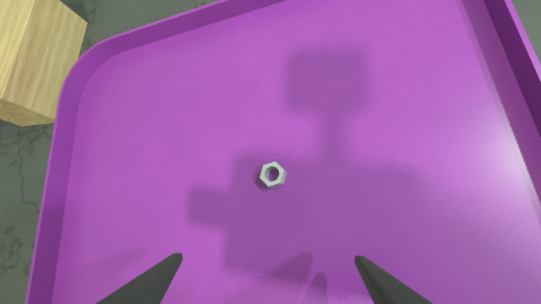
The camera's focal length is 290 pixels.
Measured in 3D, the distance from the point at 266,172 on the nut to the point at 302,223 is 3 cm.
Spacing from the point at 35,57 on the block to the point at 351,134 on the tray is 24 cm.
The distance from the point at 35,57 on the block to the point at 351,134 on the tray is 24 cm.
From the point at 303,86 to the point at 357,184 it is 7 cm.
